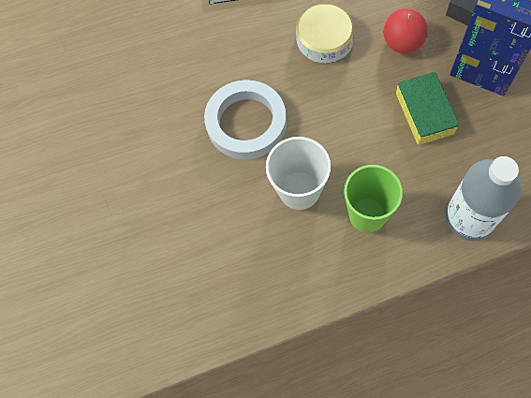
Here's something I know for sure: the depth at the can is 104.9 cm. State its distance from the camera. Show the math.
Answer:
Distance = 104.9 cm (from the question)
So the depth is 104.9 cm.
